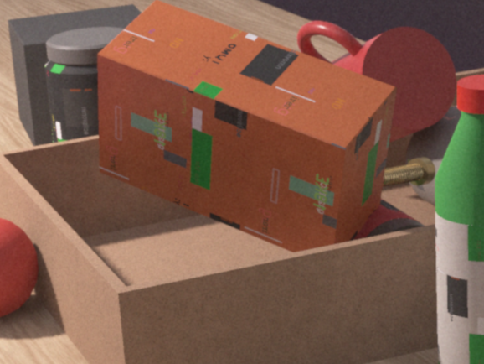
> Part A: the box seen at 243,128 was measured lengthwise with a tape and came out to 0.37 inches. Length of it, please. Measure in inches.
0.37 inches can't be right. It looks like about 7.3 inches.
